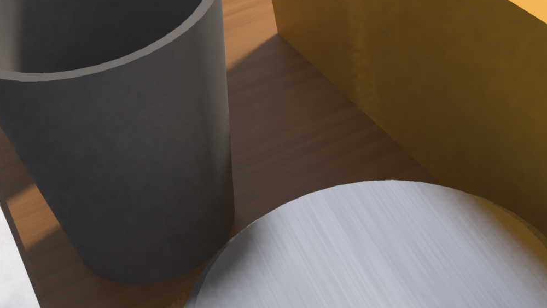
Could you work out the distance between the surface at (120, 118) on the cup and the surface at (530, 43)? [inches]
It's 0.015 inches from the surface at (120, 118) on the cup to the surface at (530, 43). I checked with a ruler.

That 0.015 inches doesn't fit this picture. I'd estimate 3.6 inches.

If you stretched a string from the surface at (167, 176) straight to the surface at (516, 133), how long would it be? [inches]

3.3 inches

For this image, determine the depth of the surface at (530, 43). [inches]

8.3 inches

